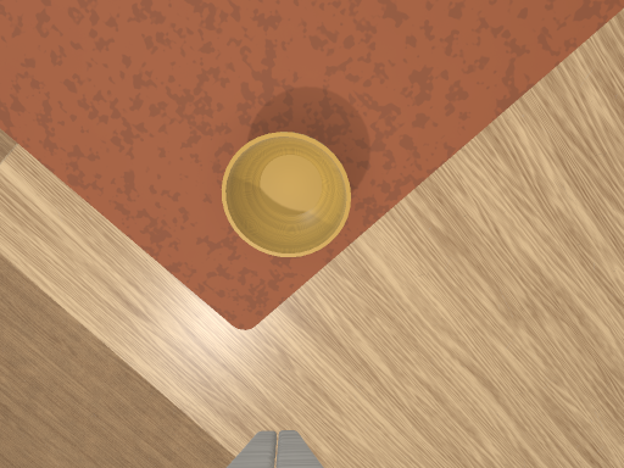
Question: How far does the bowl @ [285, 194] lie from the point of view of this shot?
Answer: About 34 centimeters

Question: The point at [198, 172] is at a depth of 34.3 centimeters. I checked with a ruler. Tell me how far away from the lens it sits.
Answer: 34.3 centimeters

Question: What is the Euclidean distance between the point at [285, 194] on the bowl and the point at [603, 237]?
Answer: About 25.2 centimeters

